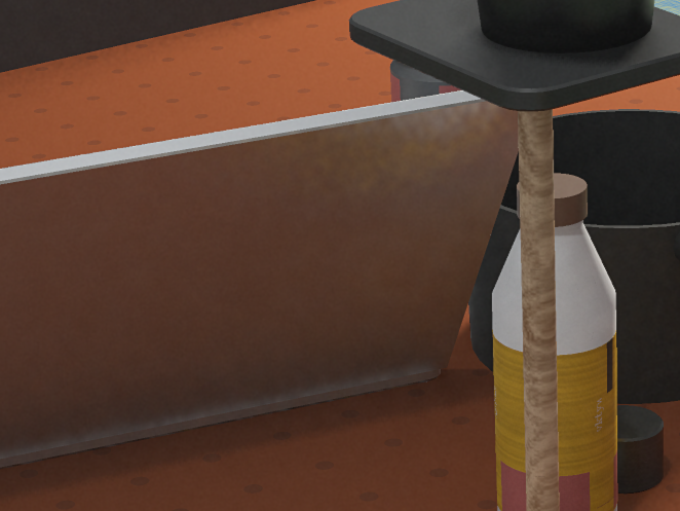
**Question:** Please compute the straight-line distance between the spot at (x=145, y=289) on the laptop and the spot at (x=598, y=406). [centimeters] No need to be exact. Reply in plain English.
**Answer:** It comes to 21 cm.

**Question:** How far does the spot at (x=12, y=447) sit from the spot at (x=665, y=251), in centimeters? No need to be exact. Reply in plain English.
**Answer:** Close to 33 cm.

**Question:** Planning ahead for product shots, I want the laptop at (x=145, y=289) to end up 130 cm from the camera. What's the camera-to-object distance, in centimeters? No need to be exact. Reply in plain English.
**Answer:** Close to 118 cm.

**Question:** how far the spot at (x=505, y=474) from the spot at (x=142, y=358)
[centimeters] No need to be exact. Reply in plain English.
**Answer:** Roughly 19 cm.

